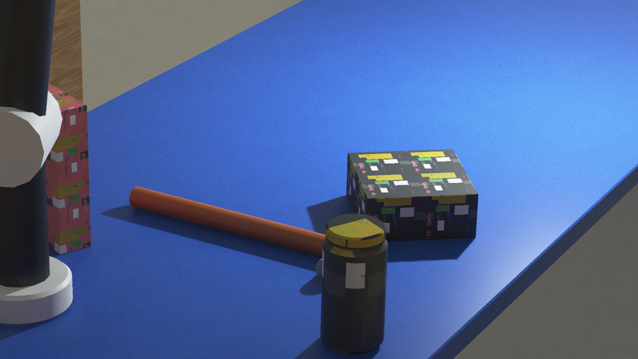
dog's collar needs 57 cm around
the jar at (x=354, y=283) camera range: 186 cm
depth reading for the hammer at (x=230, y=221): 214 cm
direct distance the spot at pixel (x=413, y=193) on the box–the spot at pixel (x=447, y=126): 36 cm
